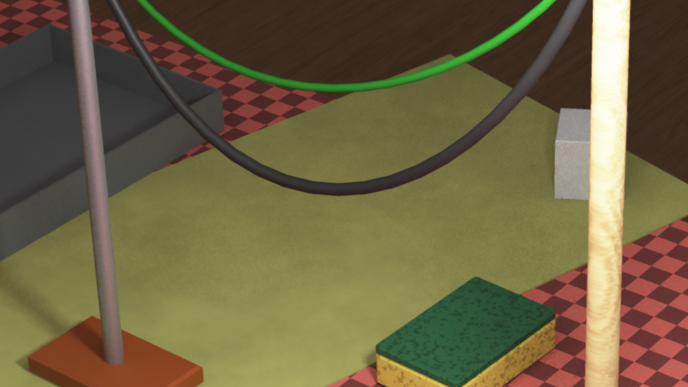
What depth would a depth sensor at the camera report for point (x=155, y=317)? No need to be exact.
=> 5 feet
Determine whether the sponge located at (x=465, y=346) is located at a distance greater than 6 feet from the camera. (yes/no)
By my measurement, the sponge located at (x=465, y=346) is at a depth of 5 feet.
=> no
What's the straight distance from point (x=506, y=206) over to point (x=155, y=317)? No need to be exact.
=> 1 foot
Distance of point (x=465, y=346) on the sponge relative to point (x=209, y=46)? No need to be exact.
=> 6 feet
